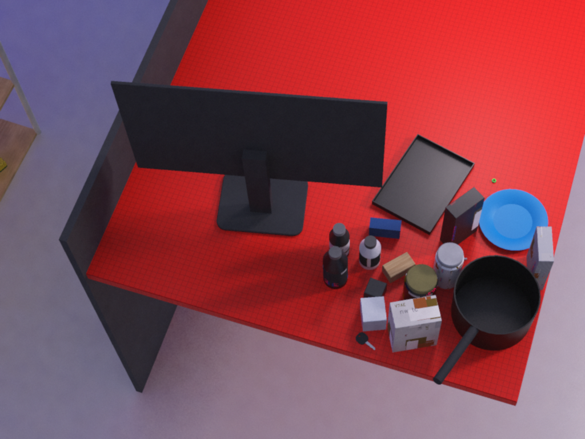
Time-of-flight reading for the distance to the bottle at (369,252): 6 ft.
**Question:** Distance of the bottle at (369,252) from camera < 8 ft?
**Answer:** Yes

